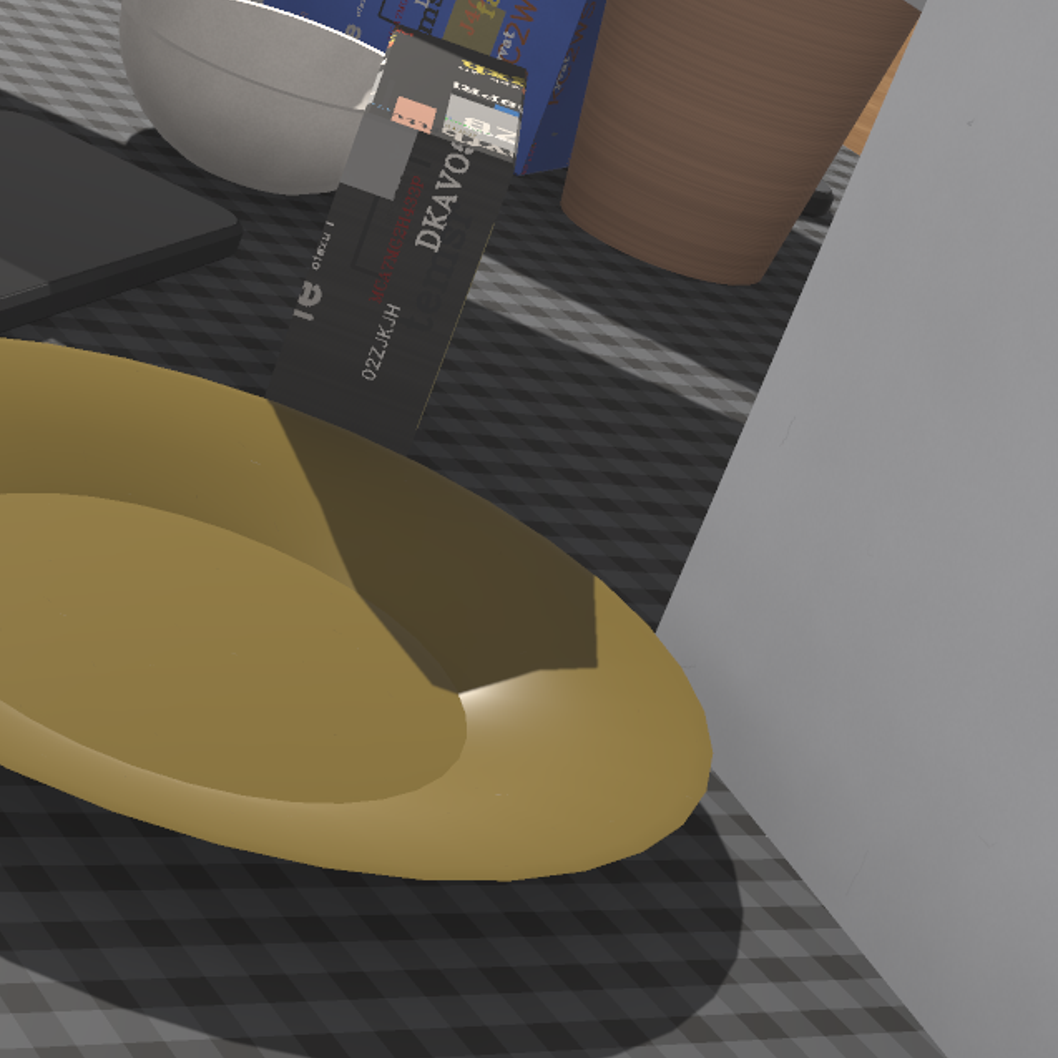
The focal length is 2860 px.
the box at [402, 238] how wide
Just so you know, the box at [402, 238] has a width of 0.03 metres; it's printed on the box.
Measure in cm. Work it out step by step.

True span: about 3.0 cm (given)
There's nothing to calculate: the width is 3.0 cm.
